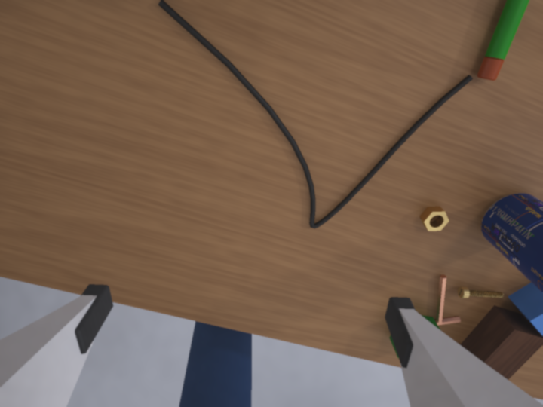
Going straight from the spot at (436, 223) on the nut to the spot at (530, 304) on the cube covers 135 mm.
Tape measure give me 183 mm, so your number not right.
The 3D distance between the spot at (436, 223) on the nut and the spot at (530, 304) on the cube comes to 183 mm.
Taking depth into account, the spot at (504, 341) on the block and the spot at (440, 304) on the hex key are 89 mm apart.
